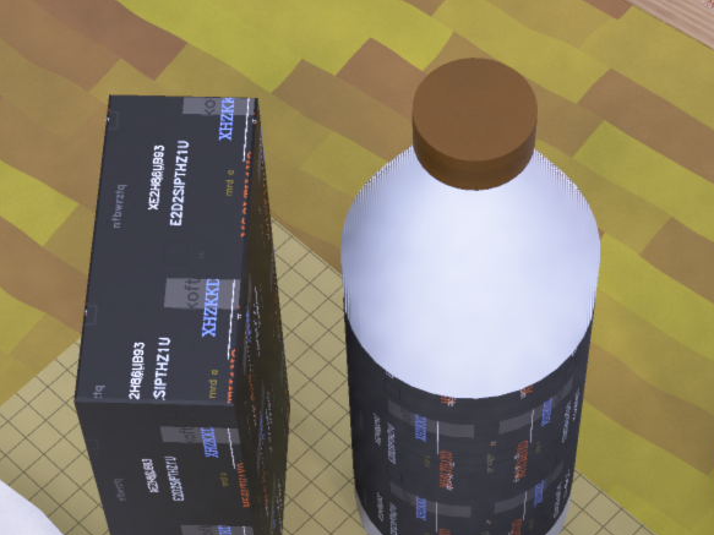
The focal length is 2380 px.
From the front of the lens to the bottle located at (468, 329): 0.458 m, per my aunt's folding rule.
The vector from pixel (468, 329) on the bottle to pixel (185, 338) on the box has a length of 0.056 m.
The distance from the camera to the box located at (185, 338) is 0.441 m.
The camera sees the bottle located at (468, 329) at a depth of 0.458 m.
